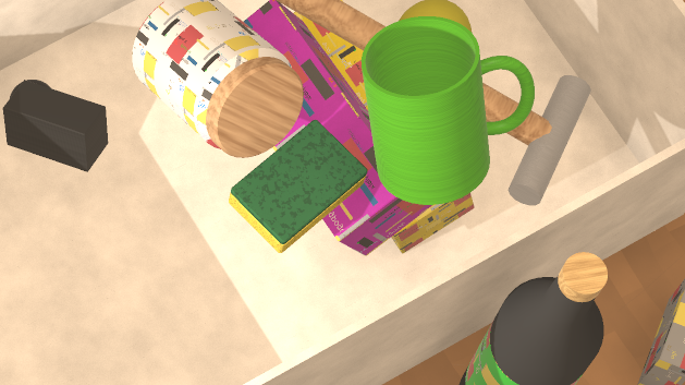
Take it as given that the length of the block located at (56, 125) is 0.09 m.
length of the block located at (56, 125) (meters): 0.09
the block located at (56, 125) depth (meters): 1.78
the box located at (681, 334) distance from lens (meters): 1.74
